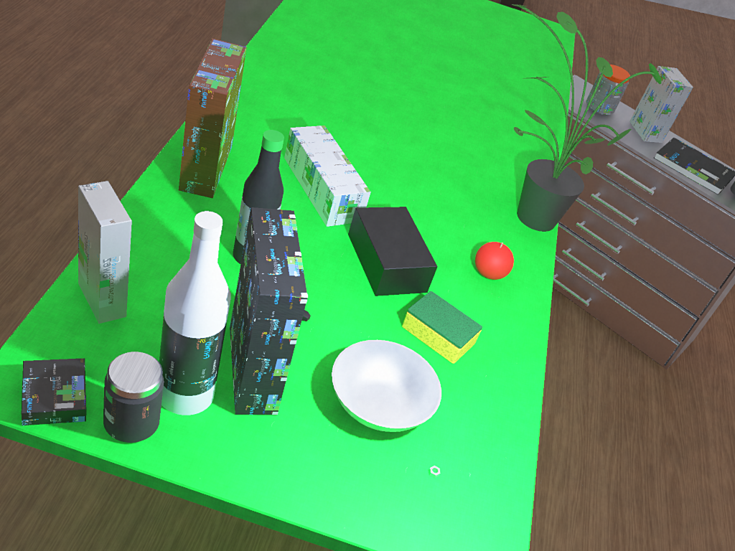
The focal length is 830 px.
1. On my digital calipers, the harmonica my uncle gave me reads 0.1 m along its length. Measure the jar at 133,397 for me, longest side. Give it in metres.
Approx. 0.115 m.
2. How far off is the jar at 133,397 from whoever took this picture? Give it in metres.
Approx. 0.974 m.
